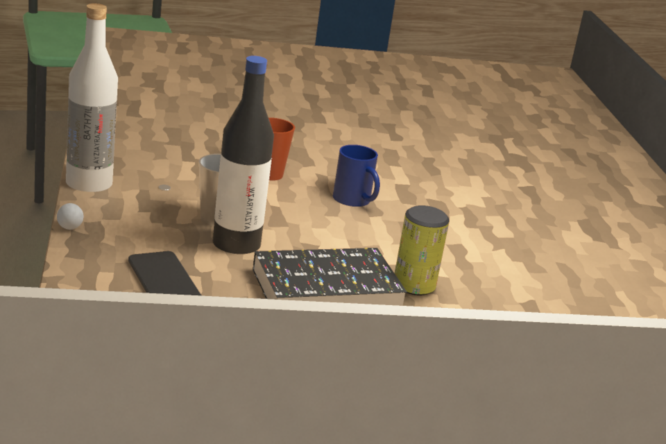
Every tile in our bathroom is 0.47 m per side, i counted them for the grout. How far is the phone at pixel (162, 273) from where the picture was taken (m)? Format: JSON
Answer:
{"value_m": 1.66}
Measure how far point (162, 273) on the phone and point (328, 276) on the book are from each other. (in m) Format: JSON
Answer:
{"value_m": 0.24}
